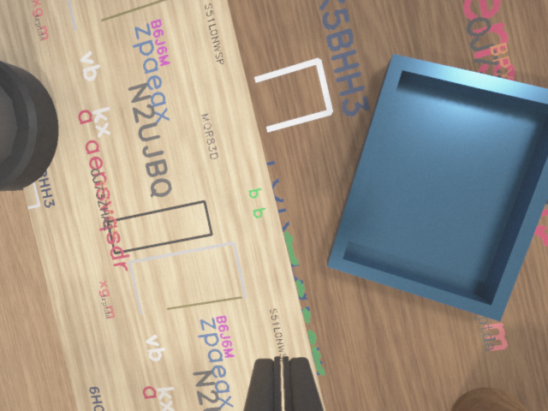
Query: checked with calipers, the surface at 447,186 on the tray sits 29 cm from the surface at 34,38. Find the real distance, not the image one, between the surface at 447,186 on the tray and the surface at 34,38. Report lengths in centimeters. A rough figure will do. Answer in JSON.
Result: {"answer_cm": 29}
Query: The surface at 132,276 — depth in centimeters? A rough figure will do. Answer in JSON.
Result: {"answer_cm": 24}
